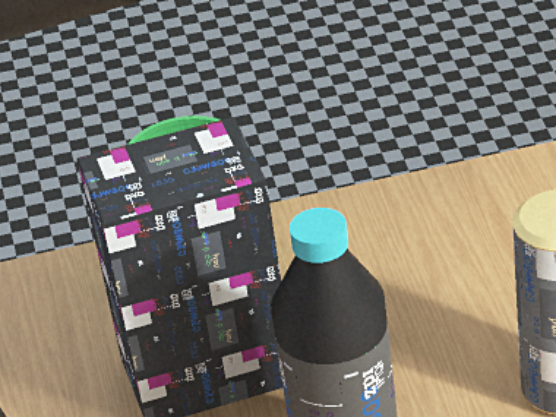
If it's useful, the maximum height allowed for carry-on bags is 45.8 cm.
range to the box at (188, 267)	119.7 cm.
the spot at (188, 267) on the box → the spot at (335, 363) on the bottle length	11.7 cm.
